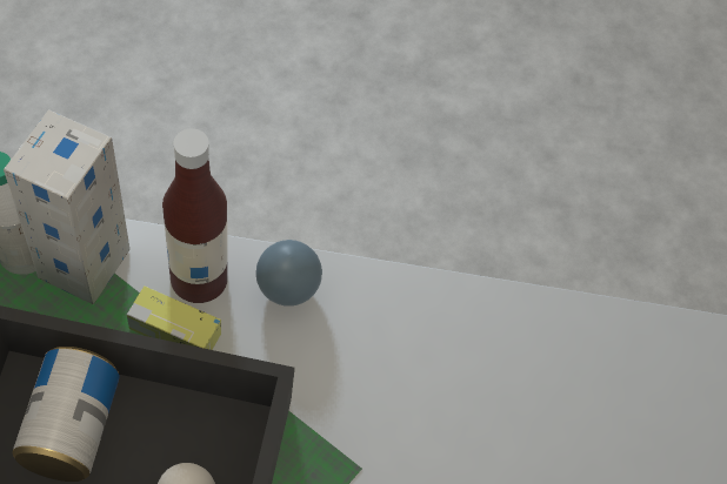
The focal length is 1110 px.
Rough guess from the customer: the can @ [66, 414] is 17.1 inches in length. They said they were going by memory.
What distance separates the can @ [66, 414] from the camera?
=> 39.8 inches
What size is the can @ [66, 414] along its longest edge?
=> 4.8 inches
